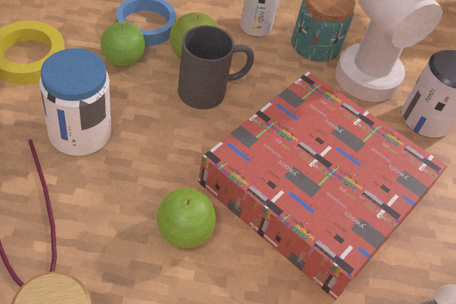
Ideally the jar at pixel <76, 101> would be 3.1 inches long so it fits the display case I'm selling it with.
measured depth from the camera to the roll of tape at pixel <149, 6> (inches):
37.4
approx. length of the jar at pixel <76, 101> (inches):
5.5
